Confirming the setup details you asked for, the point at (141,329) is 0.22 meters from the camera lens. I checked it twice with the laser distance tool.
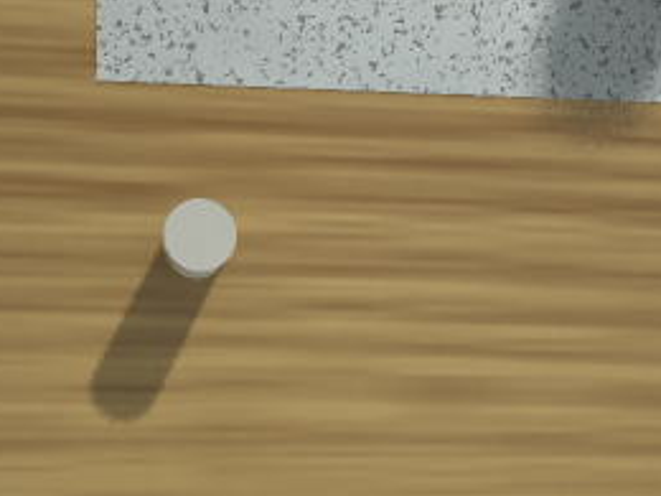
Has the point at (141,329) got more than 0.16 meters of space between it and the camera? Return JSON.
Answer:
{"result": true}
